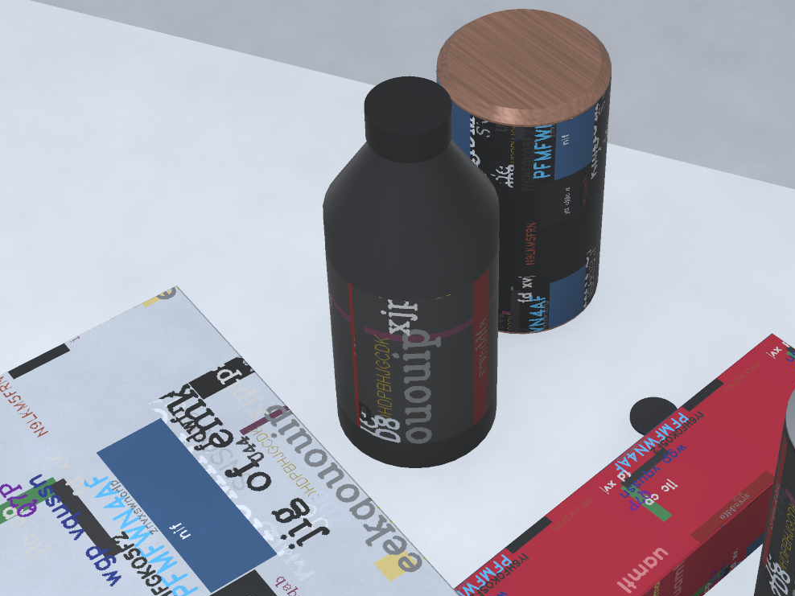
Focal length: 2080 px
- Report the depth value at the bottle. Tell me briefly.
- About 72.6 cm.
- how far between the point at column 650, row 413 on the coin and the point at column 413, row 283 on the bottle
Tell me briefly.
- My estimate is 13.9 cm.
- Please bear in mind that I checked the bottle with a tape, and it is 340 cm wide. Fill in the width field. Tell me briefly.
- It looks closer to 6.2 cm, so I'd double-check that 340 cm.
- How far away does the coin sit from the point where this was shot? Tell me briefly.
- 82 cm.
